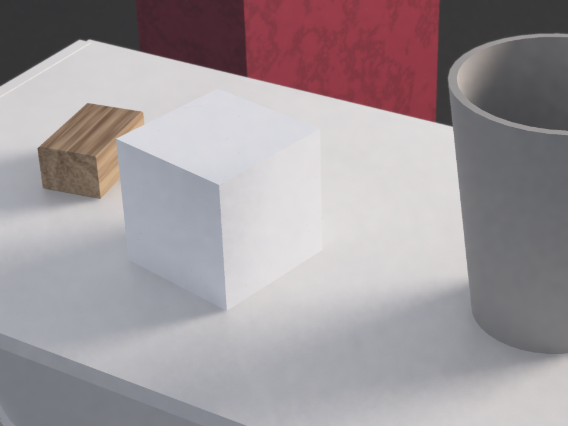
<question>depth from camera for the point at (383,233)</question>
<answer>roughly 571 mm</answer>
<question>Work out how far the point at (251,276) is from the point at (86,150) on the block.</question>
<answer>roughly 109 mm</answer>
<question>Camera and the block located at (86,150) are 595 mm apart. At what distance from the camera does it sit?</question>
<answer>595 mm</answer>
